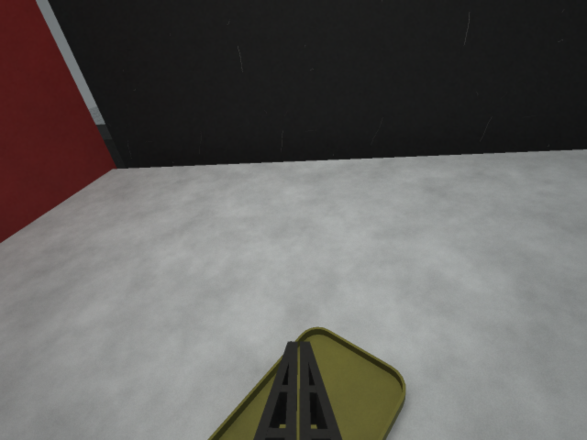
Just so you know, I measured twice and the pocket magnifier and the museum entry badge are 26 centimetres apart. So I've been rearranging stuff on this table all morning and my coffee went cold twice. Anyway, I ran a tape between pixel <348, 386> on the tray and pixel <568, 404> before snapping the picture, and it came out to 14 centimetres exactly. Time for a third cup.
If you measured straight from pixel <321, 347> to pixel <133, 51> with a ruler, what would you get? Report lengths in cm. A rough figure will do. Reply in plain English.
The distance from pixel <321, 347> to pixel <133, 51> is 63 centimetres.

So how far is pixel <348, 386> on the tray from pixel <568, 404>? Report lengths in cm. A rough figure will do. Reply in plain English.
The 3D distance between pixel <348, 386> on the tray and pixel <568, 404> comes to 14 centimetres.

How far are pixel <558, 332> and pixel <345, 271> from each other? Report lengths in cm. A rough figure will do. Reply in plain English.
The direct distance between pixel <558, 332> and pixel <345, 271> works out to 18 centimetres.

